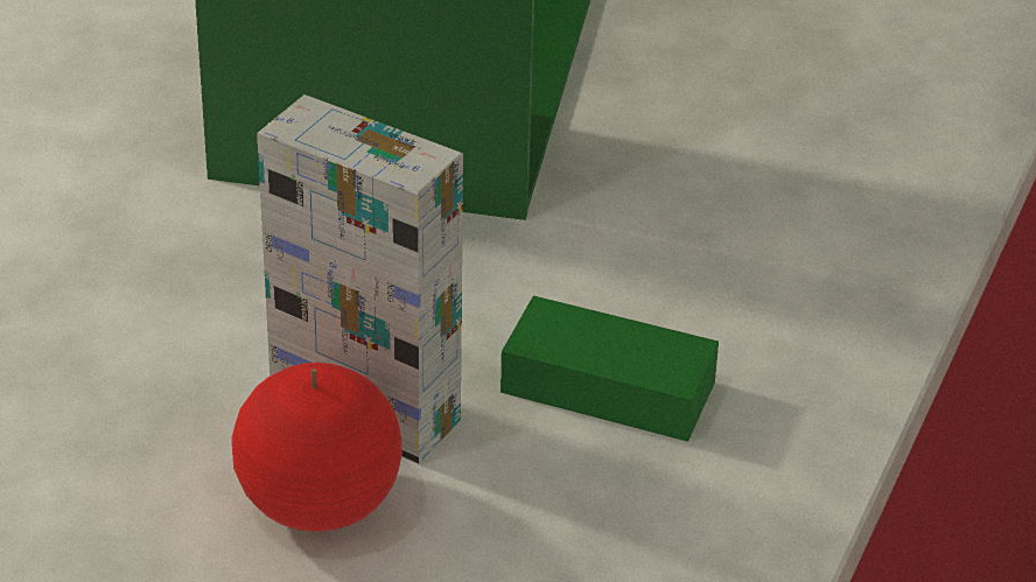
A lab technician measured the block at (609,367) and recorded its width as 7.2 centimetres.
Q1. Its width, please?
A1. 7.2 centimetres

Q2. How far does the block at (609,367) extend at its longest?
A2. Roughly 13.8 centimetres

